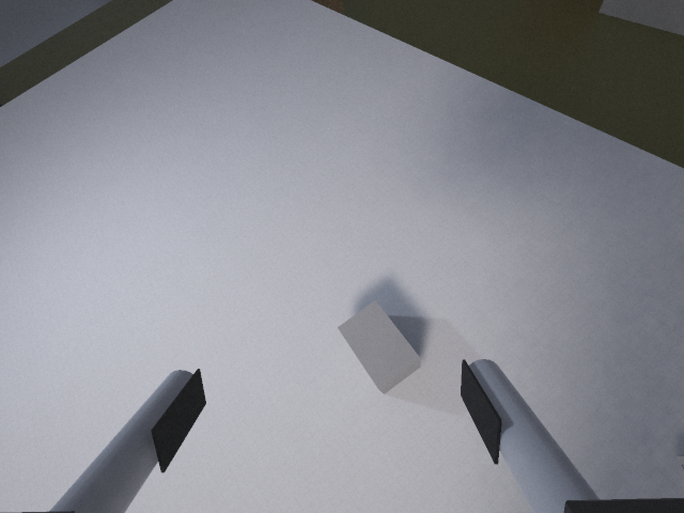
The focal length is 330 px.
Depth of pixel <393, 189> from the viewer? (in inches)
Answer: 18.5 inches
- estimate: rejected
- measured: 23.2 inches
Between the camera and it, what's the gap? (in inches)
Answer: 23.2 inches
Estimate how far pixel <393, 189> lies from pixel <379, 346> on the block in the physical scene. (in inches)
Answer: 11.8 inches
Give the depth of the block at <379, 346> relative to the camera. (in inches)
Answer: 15.9 inches
